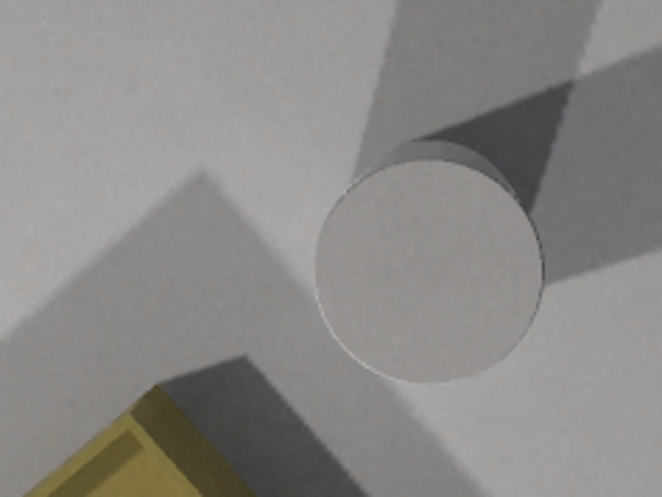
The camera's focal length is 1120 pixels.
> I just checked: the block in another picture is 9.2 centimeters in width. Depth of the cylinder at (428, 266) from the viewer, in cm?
27.1
